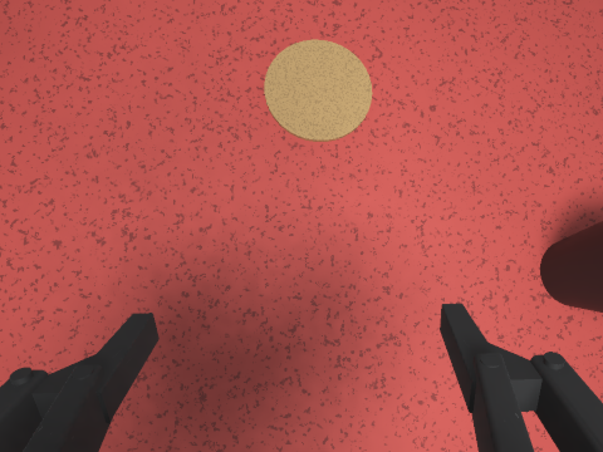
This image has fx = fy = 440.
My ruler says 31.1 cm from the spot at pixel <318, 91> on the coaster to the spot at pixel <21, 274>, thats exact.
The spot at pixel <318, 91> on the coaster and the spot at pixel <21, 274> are 31.1 cm apart.
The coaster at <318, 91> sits 43.4 cm from the camera.
